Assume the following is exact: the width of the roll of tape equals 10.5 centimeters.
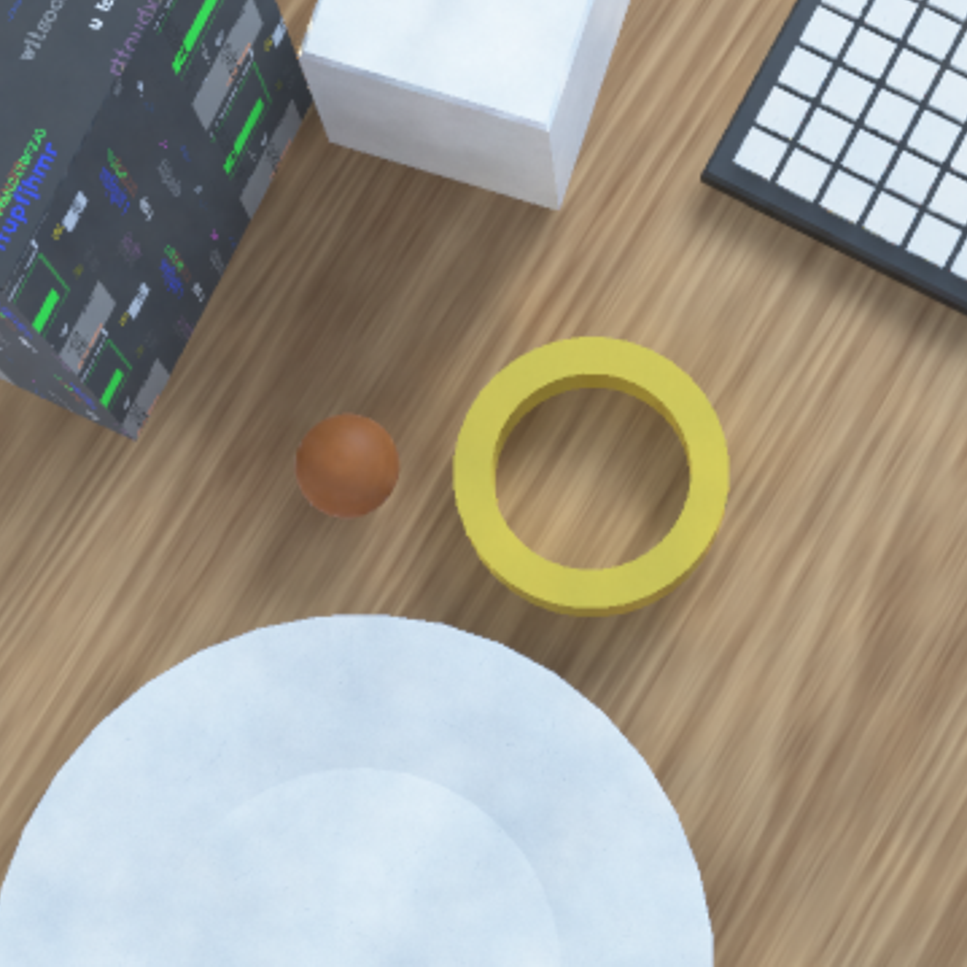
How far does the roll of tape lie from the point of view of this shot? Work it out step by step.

Actual size = 10.5 cm (as stated)
Edge pixels: (453, 476), (728, 476)
Apparent size = 728 - 453 = 275 px
Focal length ≈ 2850 px
Depth = focal length × actual size / apparent size = 2850 × 10.5 / 275 = 108.8 cm
